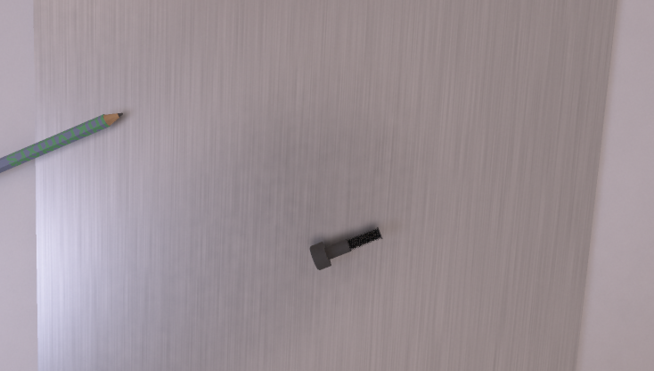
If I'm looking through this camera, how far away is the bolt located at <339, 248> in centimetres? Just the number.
29.2
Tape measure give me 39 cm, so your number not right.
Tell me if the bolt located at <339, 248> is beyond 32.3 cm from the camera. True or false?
True.
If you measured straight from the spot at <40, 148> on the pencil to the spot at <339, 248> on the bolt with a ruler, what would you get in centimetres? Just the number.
23.9
